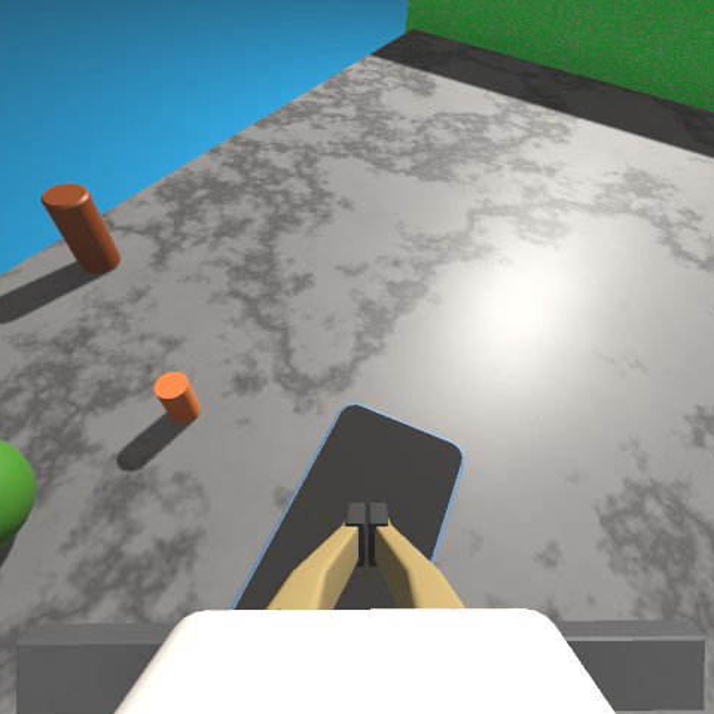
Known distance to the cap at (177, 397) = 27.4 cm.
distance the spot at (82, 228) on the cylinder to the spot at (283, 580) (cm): 29.9
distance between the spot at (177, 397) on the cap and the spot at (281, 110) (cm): 46.4
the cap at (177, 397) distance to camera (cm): 27.4
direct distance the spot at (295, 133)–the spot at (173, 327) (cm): 33
